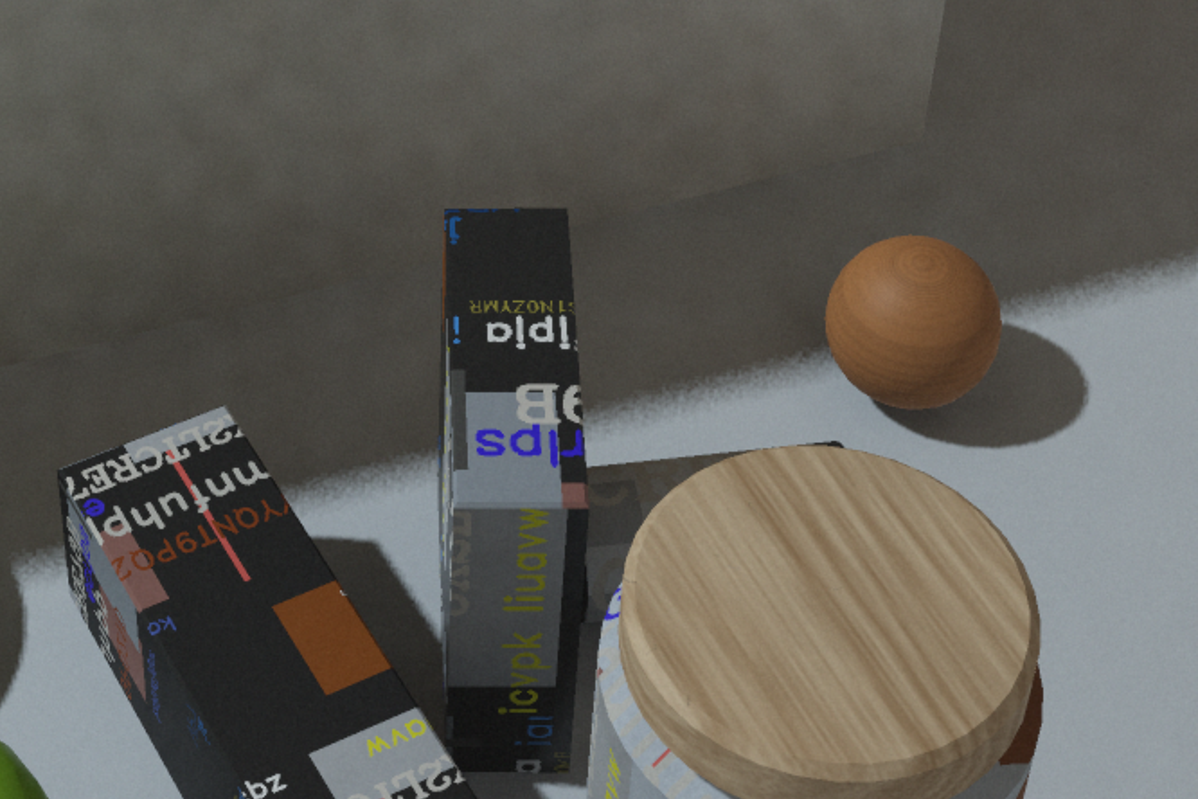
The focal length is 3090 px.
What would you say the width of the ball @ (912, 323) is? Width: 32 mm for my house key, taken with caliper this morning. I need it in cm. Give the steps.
Distance from the camera ≈ 70.0 cm
Edges: (826, 323), (1001, 323)
Size in pixels = 1001 − 826 = 175 px
Actual size = distance from the camera × size in pixels ÷ focal length = 70.0 × 175 ÷ 3090 = 4.0 cm
